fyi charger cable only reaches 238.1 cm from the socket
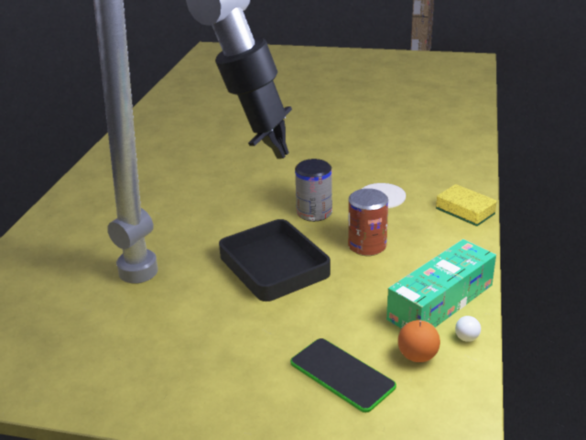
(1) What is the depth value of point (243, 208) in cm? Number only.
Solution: 154.1
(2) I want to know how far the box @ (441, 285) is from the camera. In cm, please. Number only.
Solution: 118.1
